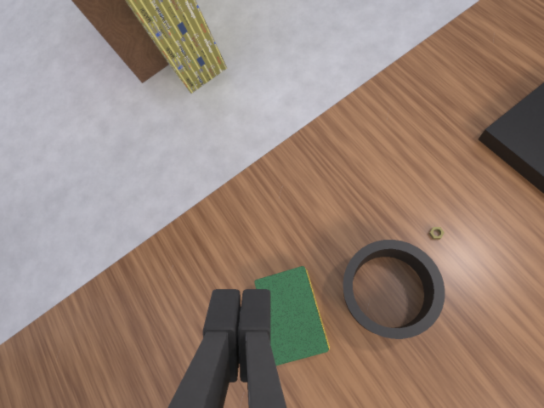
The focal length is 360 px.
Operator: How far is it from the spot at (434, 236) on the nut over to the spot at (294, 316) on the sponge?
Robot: Approx. 17.8 cm
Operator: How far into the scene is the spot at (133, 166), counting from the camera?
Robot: Approx. 140.1 cm
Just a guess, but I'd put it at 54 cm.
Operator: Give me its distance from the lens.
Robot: Approx. 140.1 cm
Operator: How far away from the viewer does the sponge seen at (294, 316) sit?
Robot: Approx. 37.5 cm
